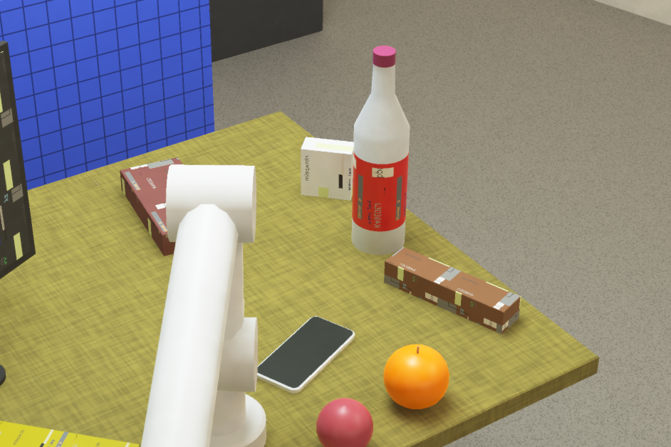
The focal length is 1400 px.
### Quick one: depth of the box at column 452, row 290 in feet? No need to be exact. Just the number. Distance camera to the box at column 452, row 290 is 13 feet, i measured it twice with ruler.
13

